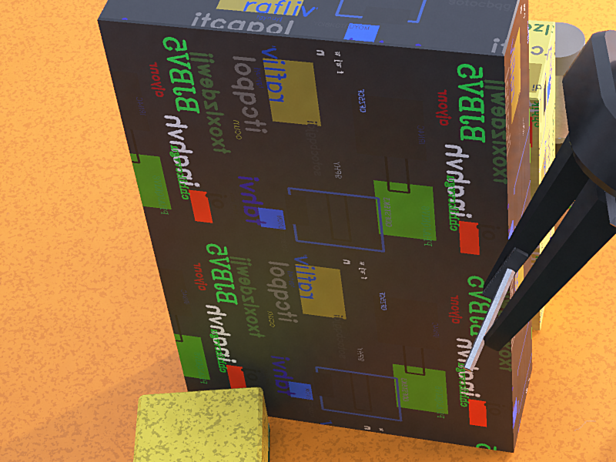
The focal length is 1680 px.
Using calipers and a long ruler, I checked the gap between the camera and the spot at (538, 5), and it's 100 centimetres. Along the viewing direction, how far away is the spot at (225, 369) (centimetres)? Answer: 78.5 centimeters
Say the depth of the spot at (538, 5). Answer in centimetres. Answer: 100 centimeters
